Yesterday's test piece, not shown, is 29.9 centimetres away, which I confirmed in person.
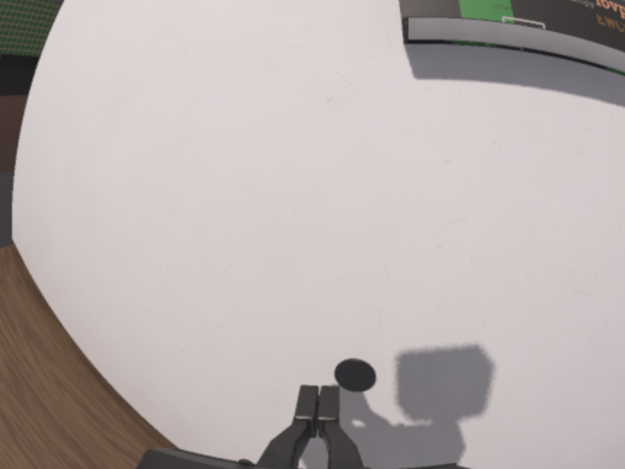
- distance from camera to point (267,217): 14.3 centimetres
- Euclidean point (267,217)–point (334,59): 8 centimetres
